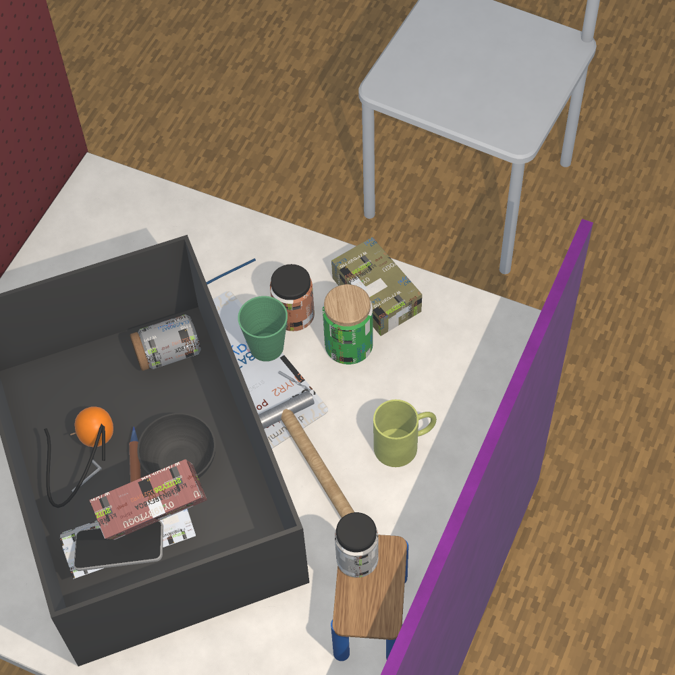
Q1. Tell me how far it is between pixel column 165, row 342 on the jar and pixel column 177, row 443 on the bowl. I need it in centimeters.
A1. 18 centimeters.

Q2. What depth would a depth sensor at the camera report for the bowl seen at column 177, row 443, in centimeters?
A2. 248 centimeters.

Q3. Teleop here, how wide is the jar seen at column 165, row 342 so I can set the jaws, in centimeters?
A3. 8 centimeters.

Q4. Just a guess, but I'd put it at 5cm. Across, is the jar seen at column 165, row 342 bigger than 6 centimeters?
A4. Yep.

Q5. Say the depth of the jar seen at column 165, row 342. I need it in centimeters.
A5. 252 centimeters.

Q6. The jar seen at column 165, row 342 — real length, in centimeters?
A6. 11 centimeters.

